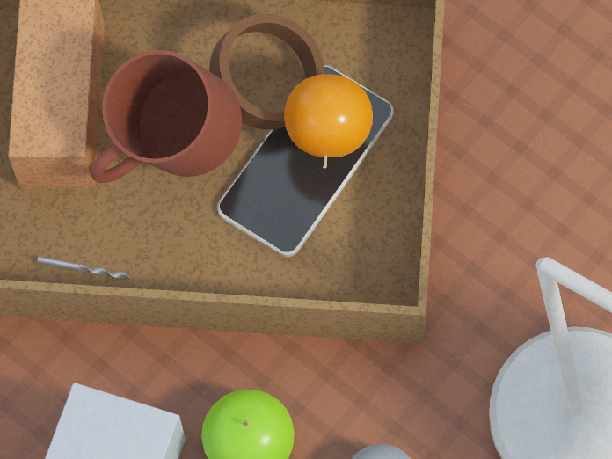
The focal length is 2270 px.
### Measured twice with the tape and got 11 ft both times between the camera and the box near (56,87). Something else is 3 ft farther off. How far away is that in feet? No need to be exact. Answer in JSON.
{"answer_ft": 14}

